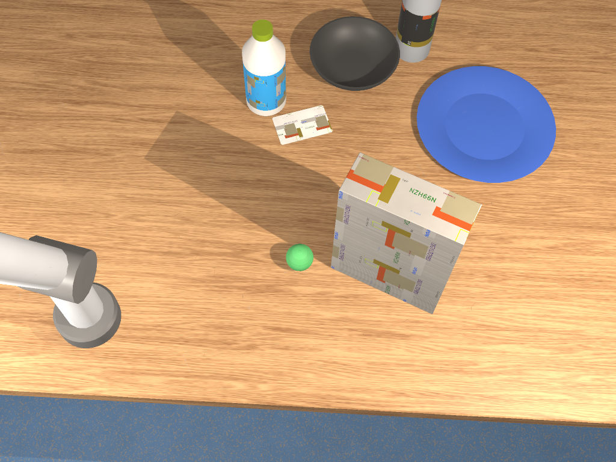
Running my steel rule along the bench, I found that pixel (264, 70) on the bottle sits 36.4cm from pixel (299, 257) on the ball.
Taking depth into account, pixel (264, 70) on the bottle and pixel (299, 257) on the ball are 36.4cm apart.
